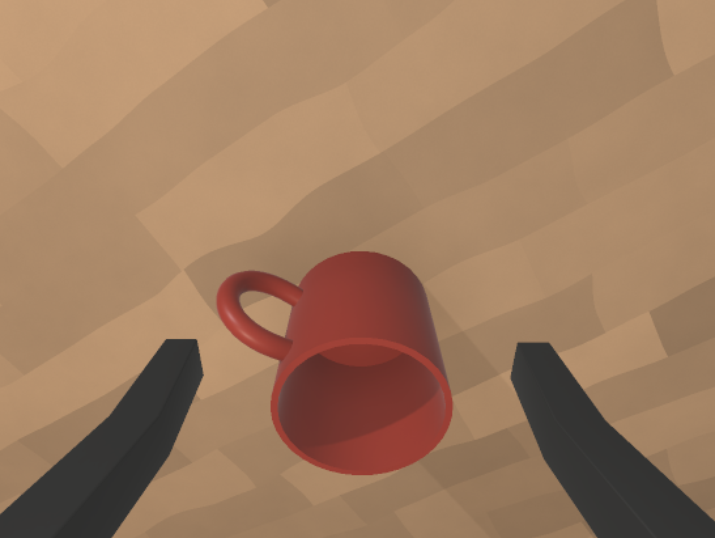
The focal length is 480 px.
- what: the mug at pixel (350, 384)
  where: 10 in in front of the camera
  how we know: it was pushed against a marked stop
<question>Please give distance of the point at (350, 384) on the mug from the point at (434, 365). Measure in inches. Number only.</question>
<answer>3</answer>
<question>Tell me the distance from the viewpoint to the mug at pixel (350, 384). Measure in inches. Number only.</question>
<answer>10</answer>
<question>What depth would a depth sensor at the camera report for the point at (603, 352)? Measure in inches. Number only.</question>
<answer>11</answer>
